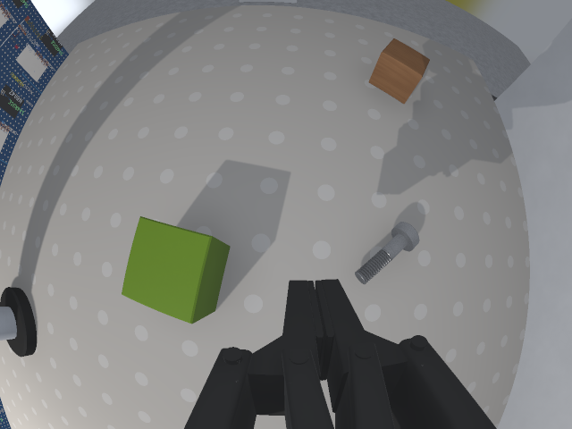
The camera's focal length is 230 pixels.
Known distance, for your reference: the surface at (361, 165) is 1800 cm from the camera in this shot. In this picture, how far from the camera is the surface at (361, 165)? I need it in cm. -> About 18.7 cm, going by the photo. Is 1800 cm a typo?
